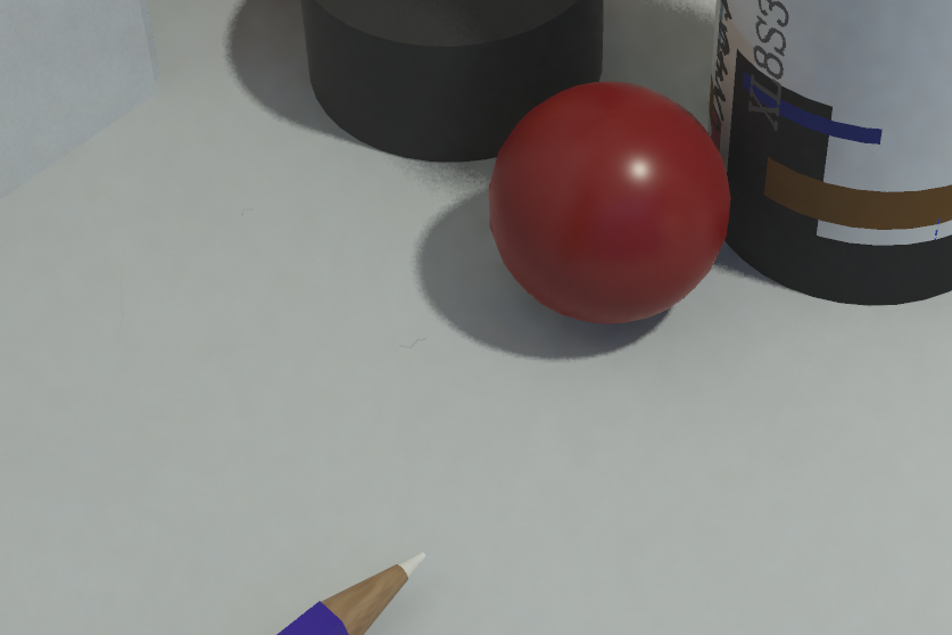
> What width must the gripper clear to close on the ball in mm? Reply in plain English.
Roughly 38 mm.
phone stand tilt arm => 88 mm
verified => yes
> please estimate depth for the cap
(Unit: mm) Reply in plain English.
About 366 mm from the camera.
